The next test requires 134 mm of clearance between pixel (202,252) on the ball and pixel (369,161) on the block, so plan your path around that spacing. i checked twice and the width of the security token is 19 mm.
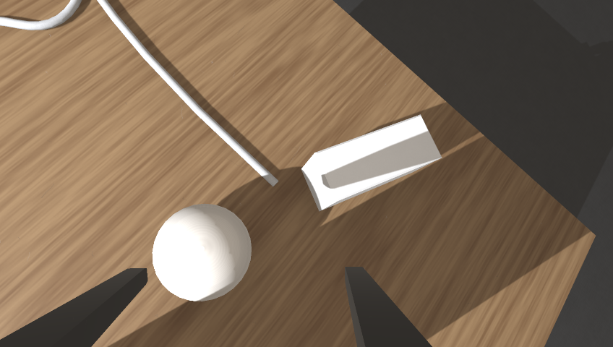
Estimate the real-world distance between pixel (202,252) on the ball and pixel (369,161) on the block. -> About 119 mm
